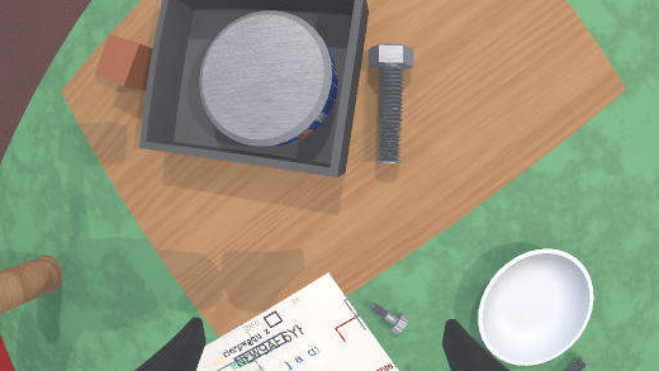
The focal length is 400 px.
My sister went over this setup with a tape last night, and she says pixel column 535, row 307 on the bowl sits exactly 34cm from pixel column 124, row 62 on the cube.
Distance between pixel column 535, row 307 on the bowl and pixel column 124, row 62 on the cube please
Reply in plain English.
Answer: According to the information above, 34cm.
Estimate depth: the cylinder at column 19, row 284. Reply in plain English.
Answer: Depth: 26.4cm.
